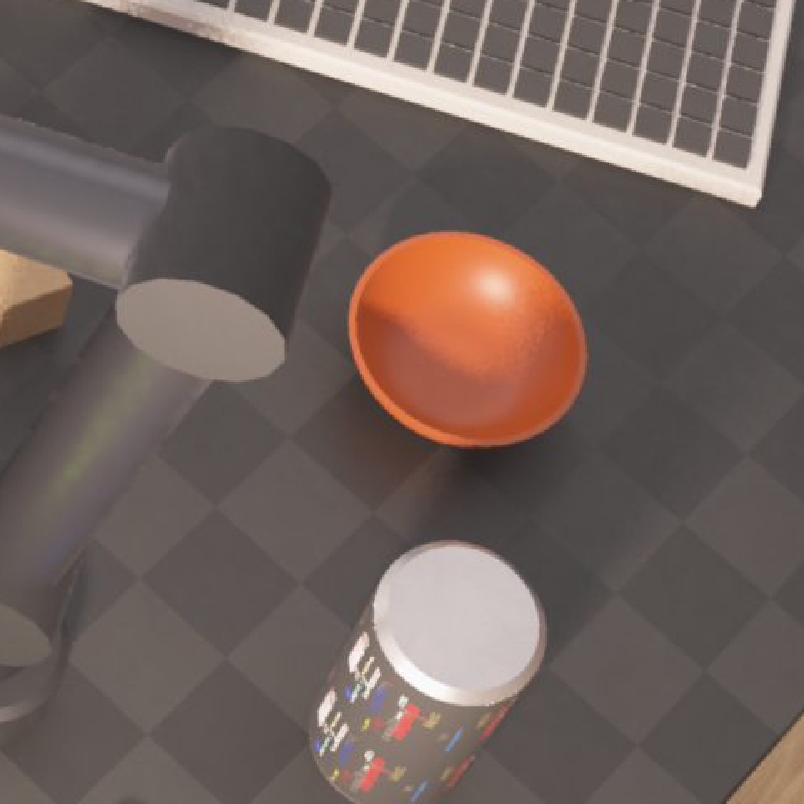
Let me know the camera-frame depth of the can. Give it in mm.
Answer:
1140
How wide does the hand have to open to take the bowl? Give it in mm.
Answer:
103
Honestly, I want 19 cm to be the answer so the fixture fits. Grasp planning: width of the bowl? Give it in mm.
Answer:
103
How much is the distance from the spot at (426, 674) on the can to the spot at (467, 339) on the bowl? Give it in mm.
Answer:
249
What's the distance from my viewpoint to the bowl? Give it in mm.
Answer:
1357
